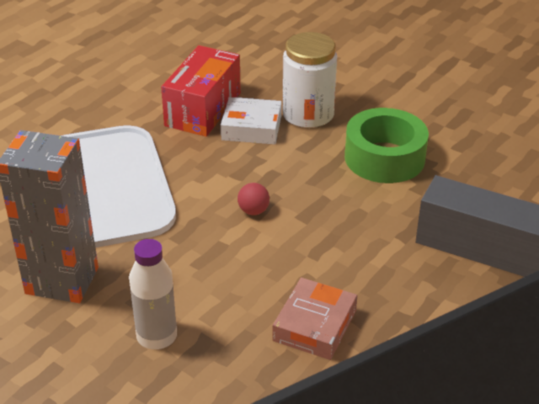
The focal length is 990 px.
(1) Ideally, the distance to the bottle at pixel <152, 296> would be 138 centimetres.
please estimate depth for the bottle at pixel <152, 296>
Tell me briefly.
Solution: About 107 centimetres.
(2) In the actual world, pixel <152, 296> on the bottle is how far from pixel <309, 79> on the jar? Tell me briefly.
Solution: They're about 47 centimetres apart.
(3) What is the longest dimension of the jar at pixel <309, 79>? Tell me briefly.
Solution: Looks like 14 centimetres.
